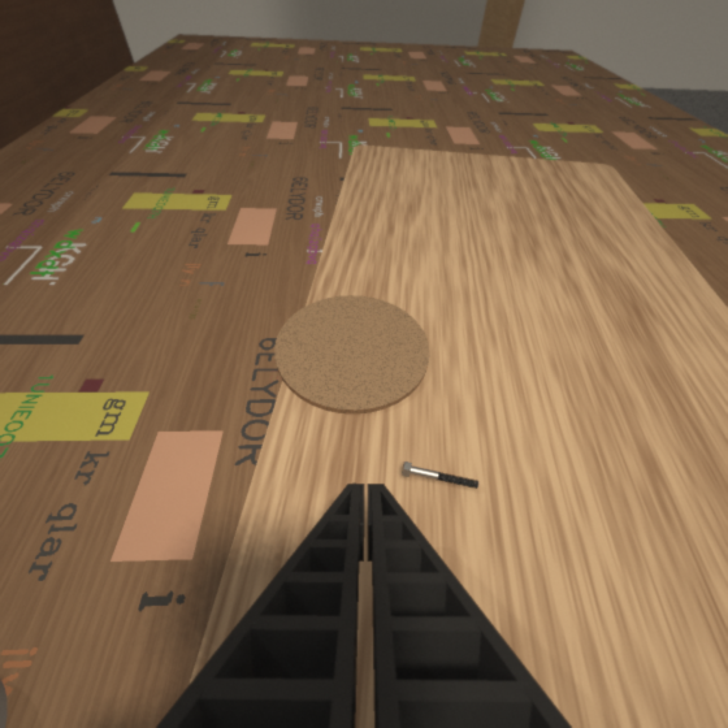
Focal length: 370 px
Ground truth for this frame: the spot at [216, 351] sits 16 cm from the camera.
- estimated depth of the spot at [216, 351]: 16 cm
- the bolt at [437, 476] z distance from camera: 12 cm
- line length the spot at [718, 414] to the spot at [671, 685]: 10 cm
